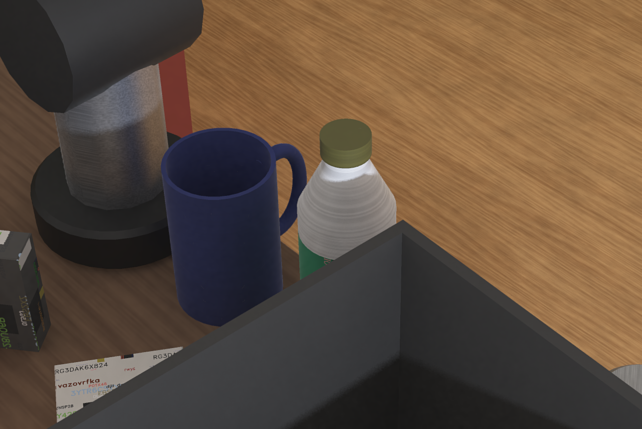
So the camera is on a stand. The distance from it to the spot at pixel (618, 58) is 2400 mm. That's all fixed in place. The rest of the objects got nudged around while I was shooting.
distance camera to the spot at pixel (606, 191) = 2131 mm
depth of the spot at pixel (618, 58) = 2400 mm
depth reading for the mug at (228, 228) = 862 mm
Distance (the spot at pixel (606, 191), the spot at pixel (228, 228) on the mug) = 1364 mm
